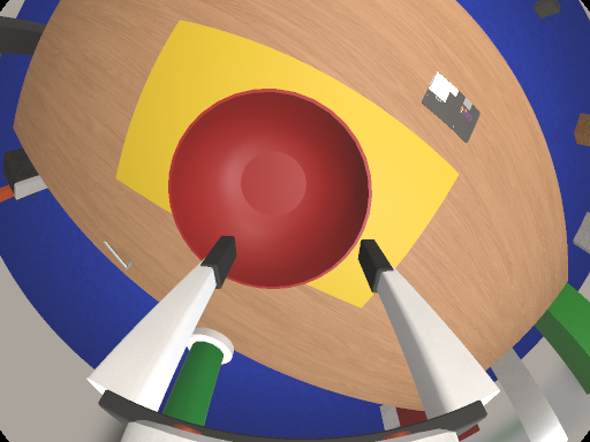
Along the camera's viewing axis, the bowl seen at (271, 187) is 249 mm out.
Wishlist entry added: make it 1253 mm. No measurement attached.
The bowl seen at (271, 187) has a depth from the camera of 249 mm.
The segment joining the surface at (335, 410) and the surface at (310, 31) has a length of 2819 mm.
